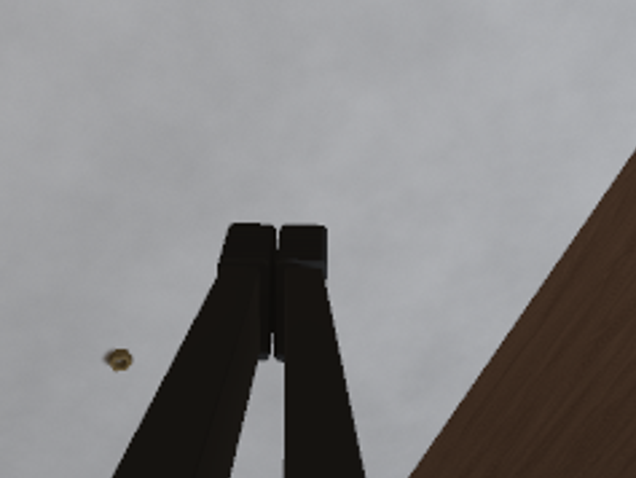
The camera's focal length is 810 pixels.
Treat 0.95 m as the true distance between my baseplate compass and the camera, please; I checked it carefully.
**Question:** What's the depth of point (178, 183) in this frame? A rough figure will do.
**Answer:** 0.36 m.

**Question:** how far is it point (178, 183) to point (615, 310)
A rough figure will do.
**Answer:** 1.35 m.

